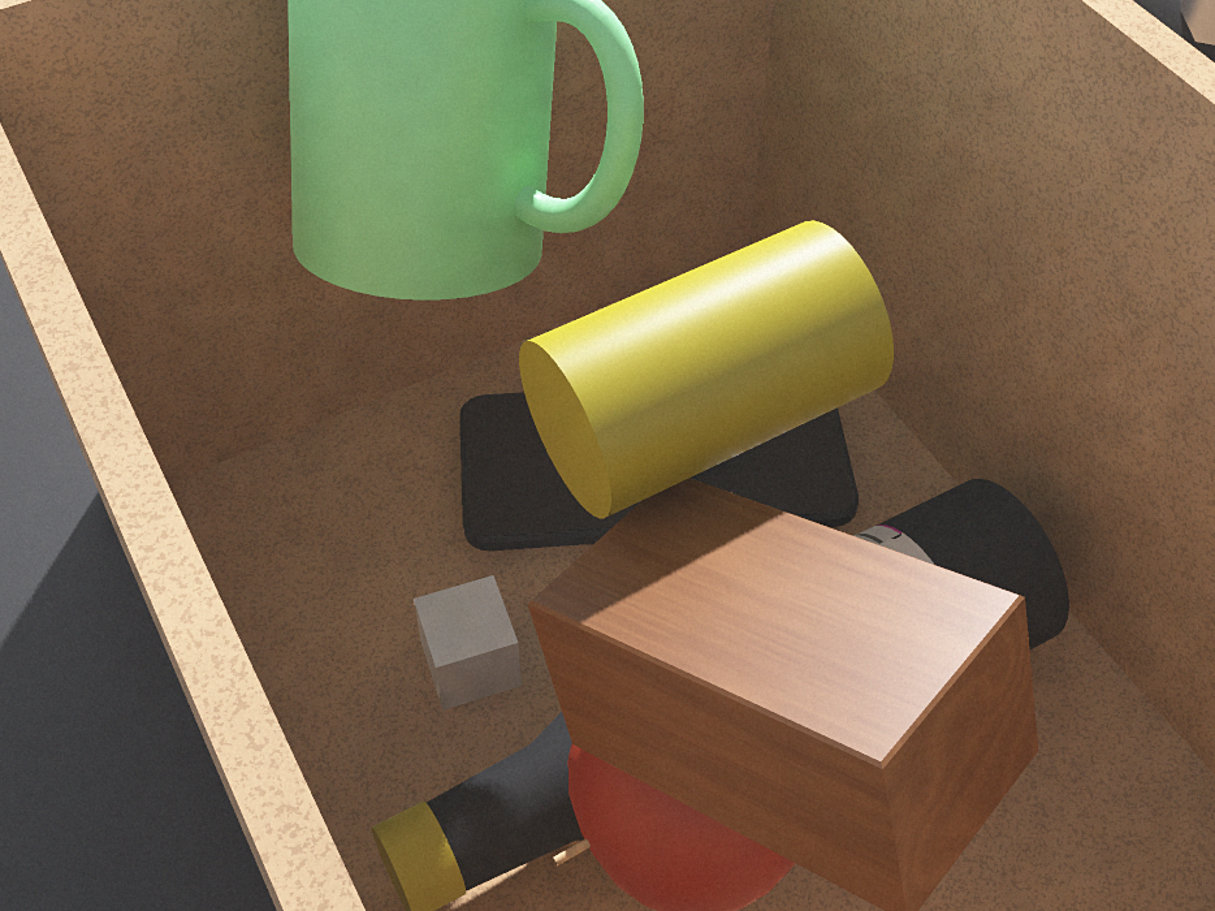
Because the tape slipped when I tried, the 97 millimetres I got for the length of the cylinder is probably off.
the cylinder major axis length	93 millimetres.
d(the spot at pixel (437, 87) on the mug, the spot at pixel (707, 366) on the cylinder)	116 millimetres.
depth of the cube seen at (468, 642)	514 millimetres.
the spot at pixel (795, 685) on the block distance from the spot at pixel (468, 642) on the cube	203 millimetres.
